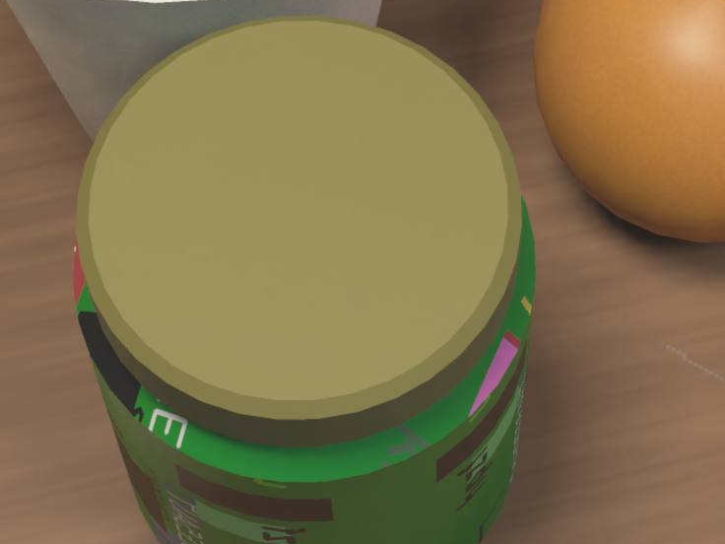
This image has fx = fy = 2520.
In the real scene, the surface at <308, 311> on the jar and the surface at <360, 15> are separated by 8.5 cm, point to point.
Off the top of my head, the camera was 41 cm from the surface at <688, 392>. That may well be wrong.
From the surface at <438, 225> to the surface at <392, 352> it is 2 cm.
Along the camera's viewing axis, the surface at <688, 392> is 44.2 cm out.
